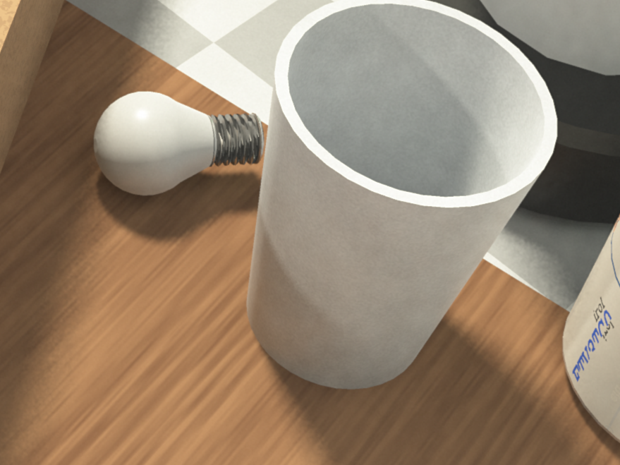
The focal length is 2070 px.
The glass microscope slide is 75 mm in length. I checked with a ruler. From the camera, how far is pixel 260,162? 564 mm
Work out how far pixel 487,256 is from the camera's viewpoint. 561 mm
